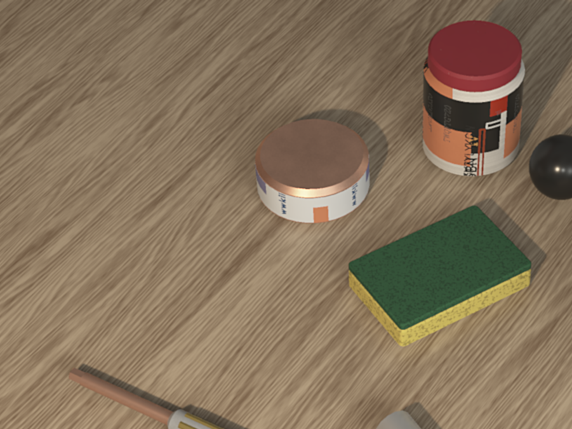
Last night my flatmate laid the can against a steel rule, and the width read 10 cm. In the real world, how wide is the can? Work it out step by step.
True span: about 10.0 cm (your figure)
So the width is 10.0 cm.
